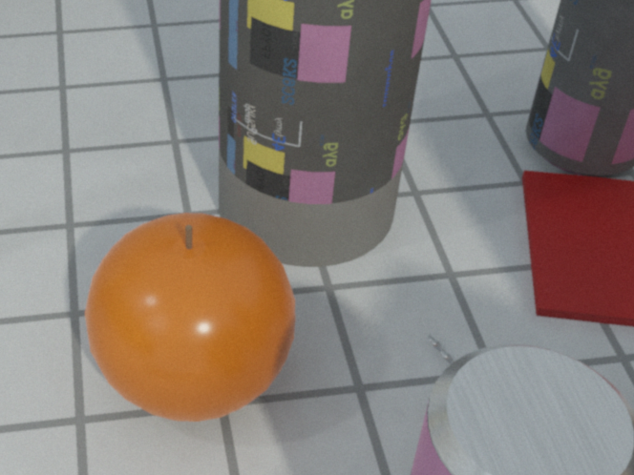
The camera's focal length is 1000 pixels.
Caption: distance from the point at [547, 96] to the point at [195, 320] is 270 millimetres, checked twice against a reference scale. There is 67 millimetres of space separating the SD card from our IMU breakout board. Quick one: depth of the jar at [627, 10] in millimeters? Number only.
503
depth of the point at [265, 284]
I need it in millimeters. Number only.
405
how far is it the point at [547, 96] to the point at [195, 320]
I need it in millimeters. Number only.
270
